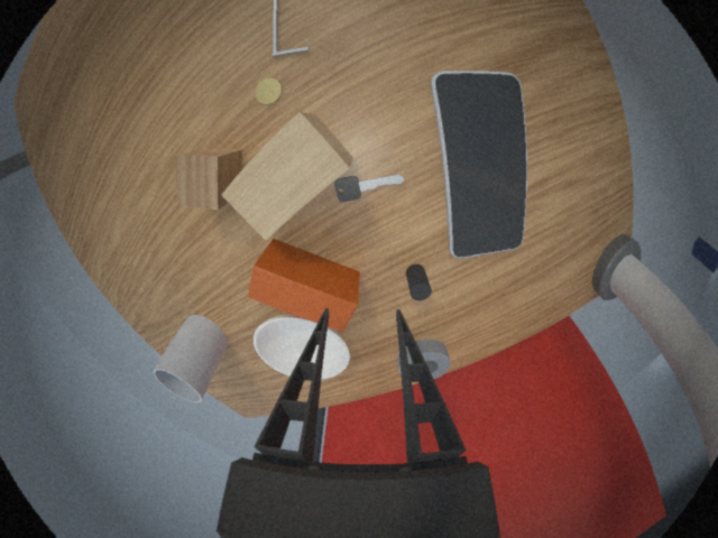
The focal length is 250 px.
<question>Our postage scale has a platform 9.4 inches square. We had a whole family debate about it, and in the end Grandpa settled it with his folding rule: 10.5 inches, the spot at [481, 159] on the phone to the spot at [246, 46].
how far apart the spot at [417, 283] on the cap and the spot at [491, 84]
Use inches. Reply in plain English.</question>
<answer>The segment joining the spot at [417, 283] on the cap and the spot at [491, 84] has a length of 8.7 inches.</answer>
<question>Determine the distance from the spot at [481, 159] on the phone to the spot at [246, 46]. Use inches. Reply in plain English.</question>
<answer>The spot at [481, 159] on the phone and the spot at [246, 46] are 10.5 inches apart.</answer>
